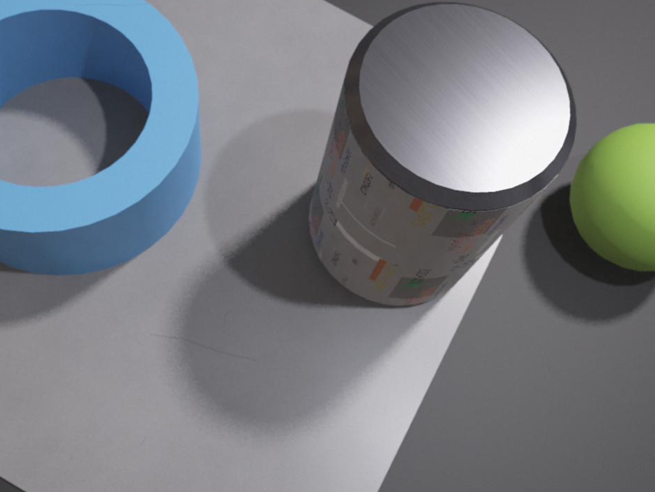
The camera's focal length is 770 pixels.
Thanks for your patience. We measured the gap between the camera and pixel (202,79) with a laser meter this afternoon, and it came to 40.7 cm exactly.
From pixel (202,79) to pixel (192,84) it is 6.8 cm.
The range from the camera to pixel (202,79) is 40.7 cm.
